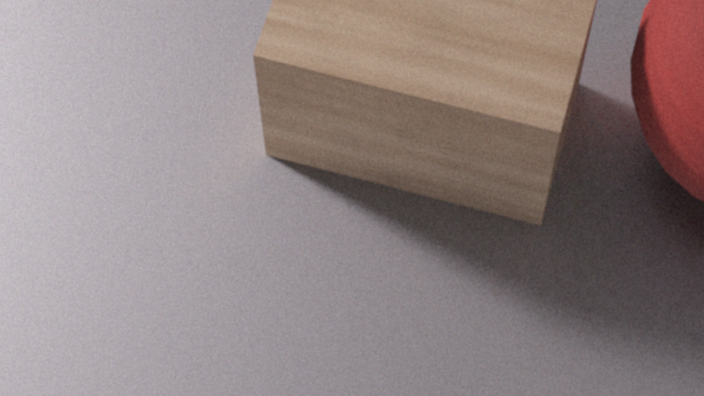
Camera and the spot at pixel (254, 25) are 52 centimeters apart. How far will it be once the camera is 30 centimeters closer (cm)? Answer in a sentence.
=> Going by the figure you gave, it's 22 centimeters.
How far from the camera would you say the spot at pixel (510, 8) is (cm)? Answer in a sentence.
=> Along the camera's viewing axis, the spot at pixel (510, 8) is 45.5 centimeters out.
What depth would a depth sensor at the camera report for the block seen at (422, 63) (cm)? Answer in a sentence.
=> The block seen at (422, 63) is at a depth of 44.8 centimeters.
